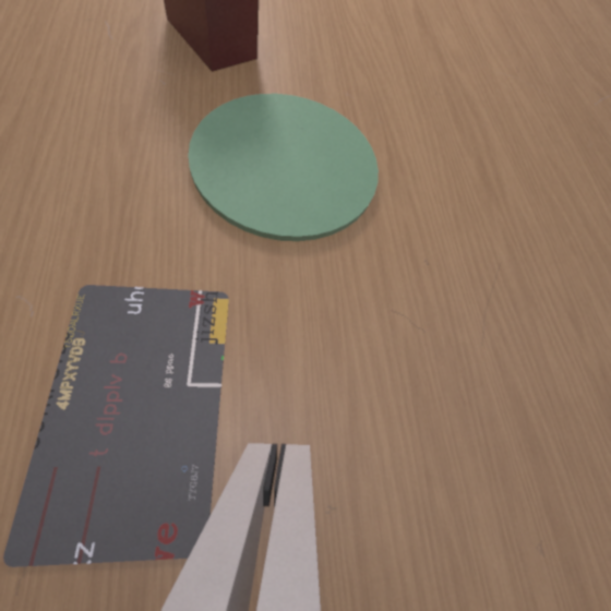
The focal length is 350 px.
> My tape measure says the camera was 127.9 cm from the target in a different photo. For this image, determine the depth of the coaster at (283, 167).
Roughly 16.3 cm
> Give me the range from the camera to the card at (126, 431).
Roughly 11.1 cm
